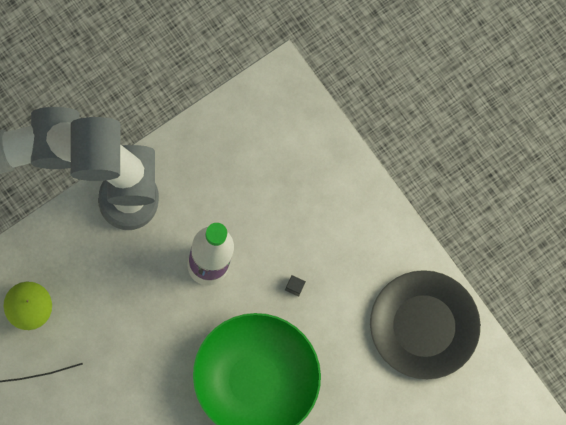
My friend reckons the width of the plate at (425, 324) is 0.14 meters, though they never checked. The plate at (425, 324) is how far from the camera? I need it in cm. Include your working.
Real size ≈ 16.2 cm
Opposite edges: (370, 324), (480, 324)
Apparent size = 480 − 370 = 110 px
Focal length ≈ 2680 px
Depth = focal length × real size / apparent size = 2680 × 16.2 / 110 = 394.7 cm
